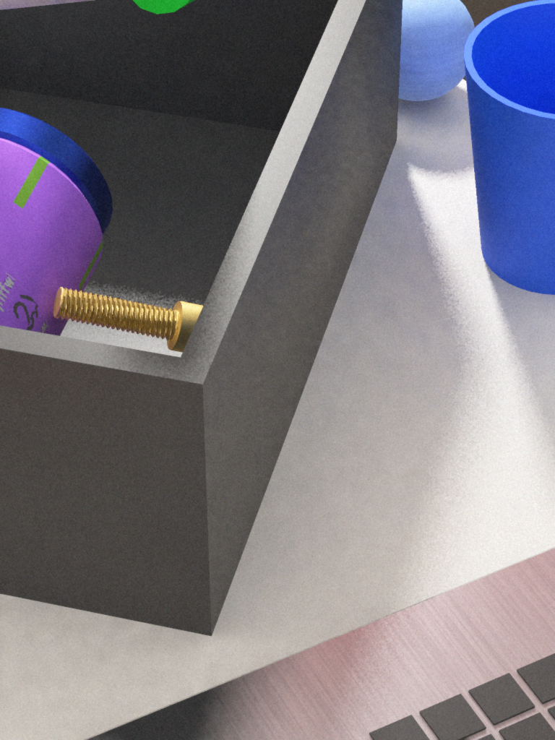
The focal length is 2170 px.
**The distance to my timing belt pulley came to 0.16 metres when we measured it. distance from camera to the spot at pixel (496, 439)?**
Roughly 0.832 metres

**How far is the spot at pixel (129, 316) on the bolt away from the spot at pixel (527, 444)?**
Roughly 0.161 metres

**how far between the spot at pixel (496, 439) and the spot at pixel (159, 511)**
Roughly 0.165 metres

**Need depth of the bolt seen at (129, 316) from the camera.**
Roughly 0.798 metres

